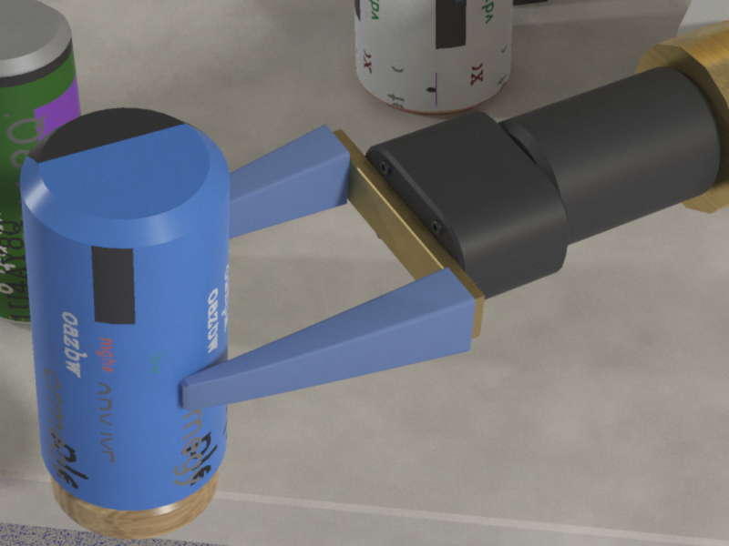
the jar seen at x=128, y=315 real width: 2.4 inches
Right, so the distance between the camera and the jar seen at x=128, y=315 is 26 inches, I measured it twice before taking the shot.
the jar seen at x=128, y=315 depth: 26 inches
